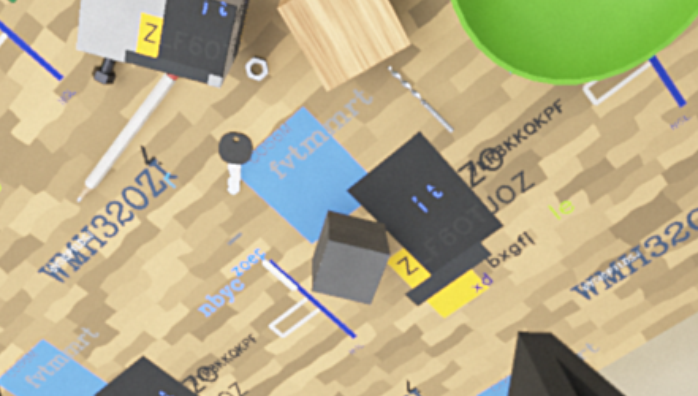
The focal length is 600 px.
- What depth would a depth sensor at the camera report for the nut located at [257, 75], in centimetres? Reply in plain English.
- Its depth is about 38.5 centimeters.
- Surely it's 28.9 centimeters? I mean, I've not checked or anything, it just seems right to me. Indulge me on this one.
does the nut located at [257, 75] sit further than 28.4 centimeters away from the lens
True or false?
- true
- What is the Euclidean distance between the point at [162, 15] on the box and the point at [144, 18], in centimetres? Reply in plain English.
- Approximately 0.9 centimeters.
